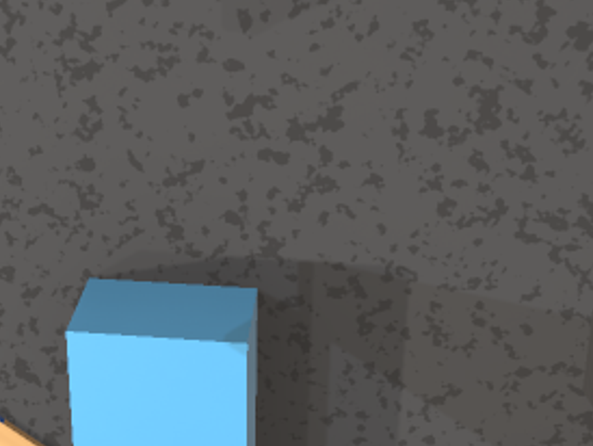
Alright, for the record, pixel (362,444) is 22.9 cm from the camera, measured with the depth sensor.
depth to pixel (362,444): 22.9 cm
